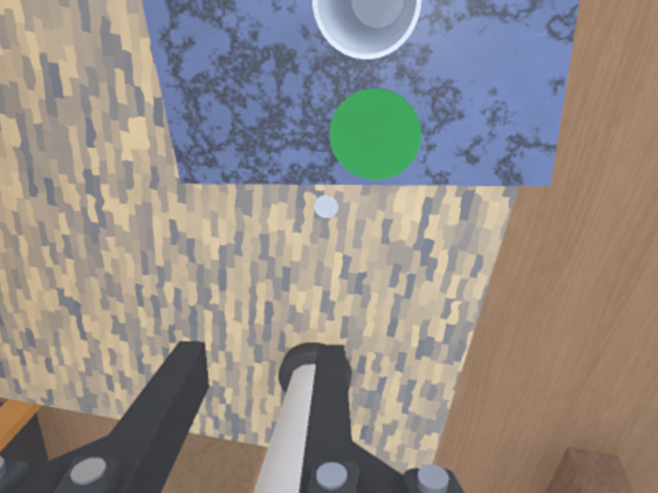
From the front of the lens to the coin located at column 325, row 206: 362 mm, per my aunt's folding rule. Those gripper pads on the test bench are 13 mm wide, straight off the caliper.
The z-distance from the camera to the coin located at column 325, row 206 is 362 mm.
